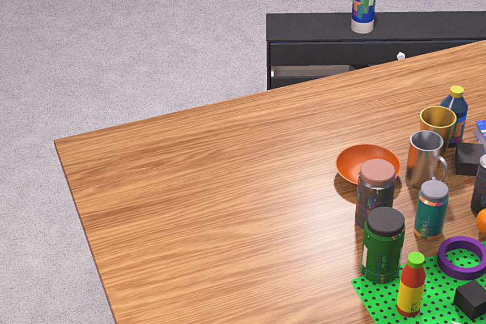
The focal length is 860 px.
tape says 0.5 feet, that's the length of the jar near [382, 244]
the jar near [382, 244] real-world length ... 0.5 feet
